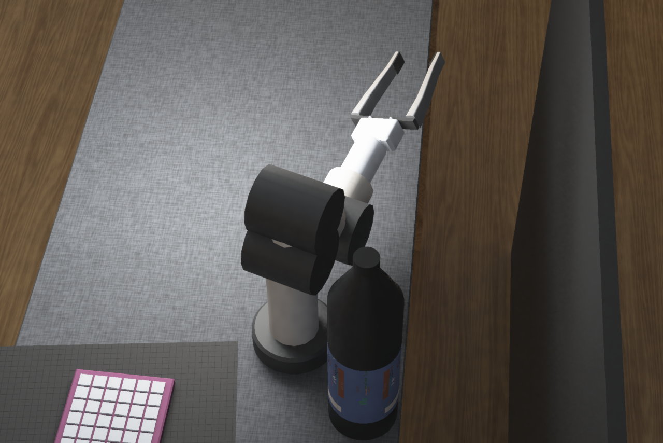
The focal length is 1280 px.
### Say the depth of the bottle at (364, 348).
1.45 m

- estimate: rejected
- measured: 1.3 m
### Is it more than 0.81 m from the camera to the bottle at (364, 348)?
Yes

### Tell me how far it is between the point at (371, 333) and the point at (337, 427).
0.2 m

